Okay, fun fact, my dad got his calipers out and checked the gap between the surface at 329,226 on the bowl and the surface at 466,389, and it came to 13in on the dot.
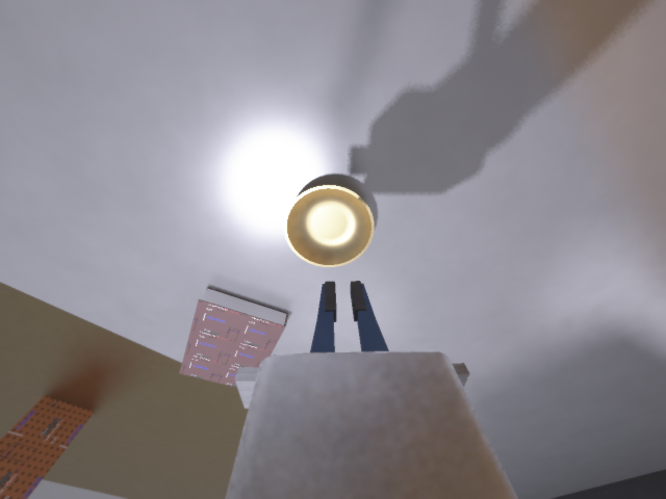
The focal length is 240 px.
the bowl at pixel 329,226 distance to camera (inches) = 8.6
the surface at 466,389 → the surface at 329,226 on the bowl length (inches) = 13
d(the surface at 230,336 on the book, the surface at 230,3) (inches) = 10.8
